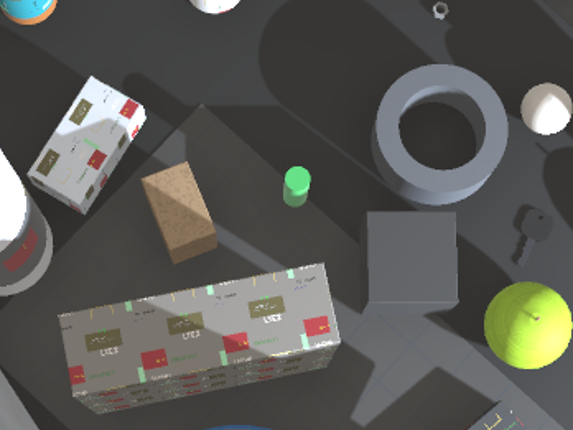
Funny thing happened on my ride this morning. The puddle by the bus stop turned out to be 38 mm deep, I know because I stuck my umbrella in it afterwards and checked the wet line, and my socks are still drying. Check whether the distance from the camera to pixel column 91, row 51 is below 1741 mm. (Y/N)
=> Y
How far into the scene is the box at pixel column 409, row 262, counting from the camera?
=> 1130 mm
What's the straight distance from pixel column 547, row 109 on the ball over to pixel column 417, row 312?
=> 211 mm
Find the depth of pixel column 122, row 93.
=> 1227 mm
